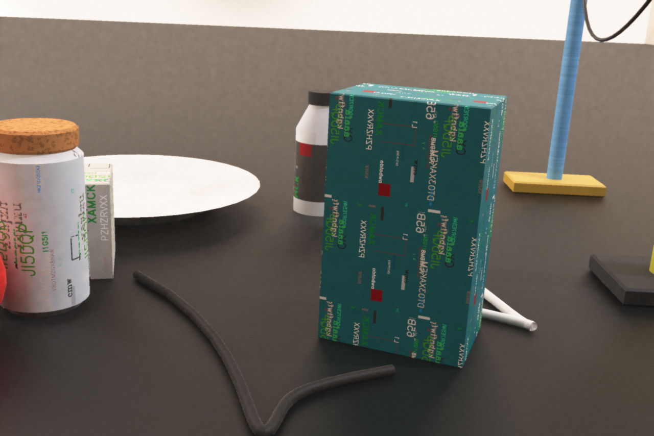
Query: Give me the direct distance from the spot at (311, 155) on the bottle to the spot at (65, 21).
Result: Approximately 4.05 meters.
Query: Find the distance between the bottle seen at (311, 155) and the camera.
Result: Around 0.758 meters.
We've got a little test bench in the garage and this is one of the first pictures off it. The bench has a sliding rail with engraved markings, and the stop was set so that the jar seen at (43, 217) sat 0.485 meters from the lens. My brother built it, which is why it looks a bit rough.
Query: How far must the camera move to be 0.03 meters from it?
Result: Going by the figure you gave, it's 0.455 meters.
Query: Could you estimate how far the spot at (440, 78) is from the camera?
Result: The depth is 2.231 meters.
